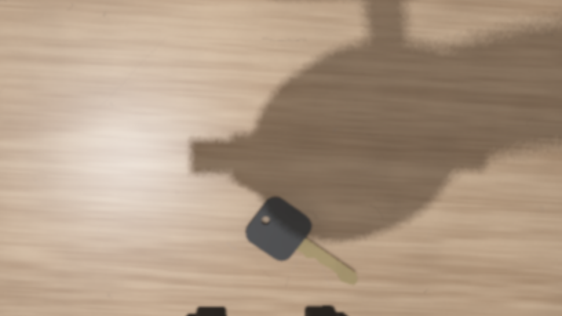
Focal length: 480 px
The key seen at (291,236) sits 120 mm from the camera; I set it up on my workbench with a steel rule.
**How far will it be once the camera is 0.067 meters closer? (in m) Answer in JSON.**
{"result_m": 0.053}

